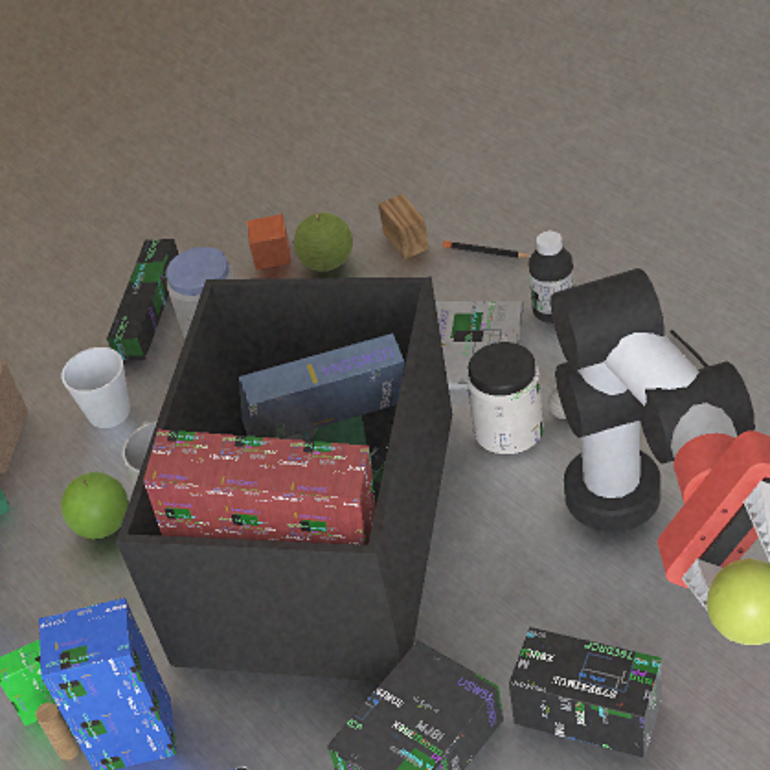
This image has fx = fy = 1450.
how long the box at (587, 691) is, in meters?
0.13
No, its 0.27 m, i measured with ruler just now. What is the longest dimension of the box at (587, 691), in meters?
0.27
